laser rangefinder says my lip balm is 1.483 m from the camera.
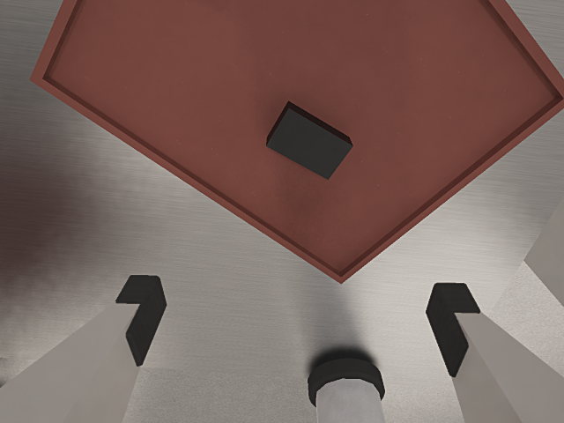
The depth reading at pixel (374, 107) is 0.25 m.
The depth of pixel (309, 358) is 0.411 m.
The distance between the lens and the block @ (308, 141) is 0.246 m.
